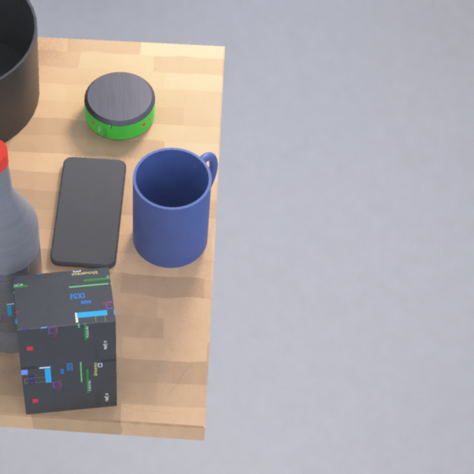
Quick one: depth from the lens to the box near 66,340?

About 1.49 m.

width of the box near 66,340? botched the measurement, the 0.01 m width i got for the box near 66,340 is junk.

It's about 0.1 m across.

